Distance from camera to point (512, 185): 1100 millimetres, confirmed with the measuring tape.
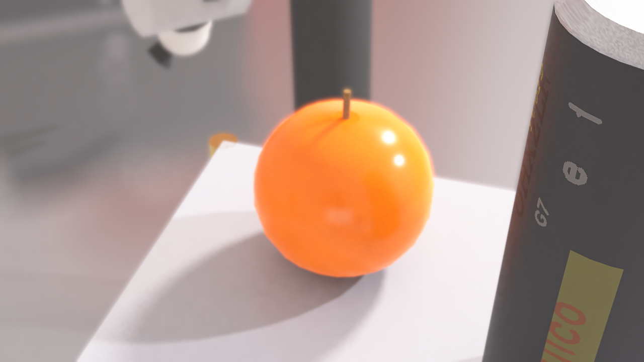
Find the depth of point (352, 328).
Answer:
Around 266 millimetres.
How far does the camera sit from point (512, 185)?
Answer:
1100 millimetres.
